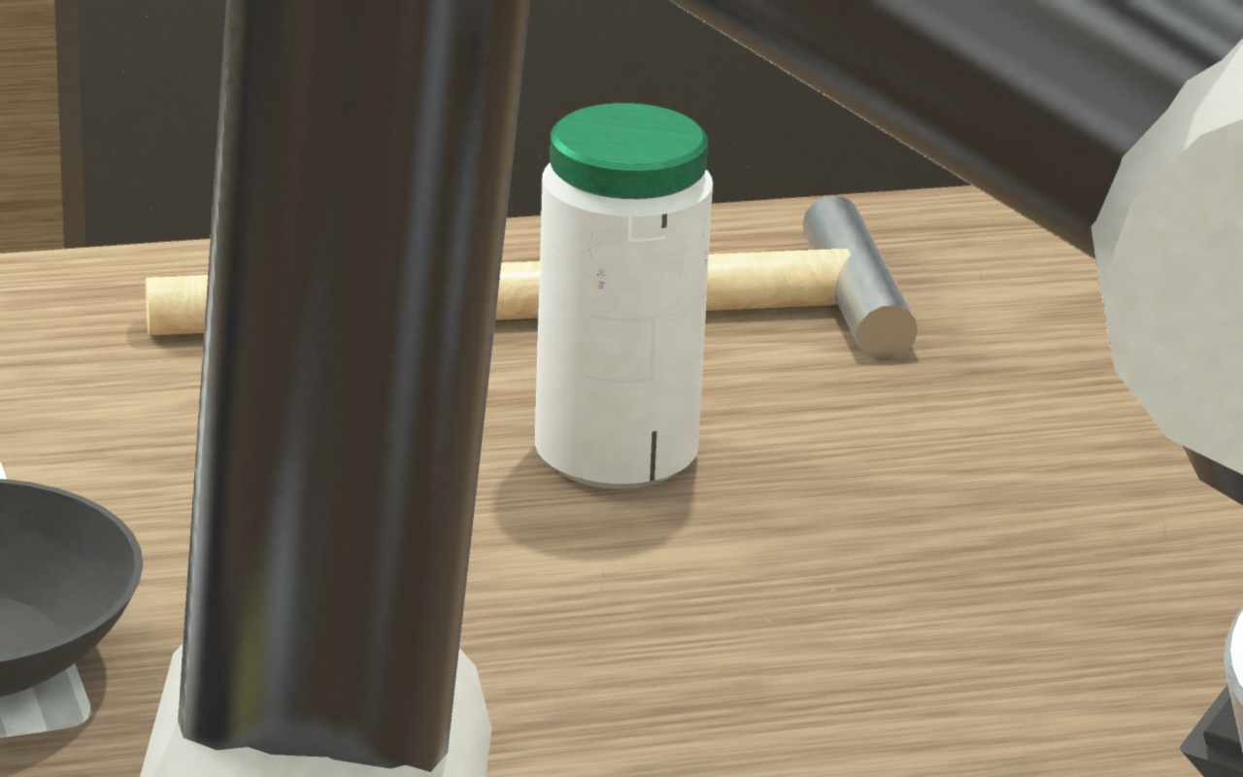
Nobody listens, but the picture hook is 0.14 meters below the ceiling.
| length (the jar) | 0.15 meters |
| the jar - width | 0.07 meters |
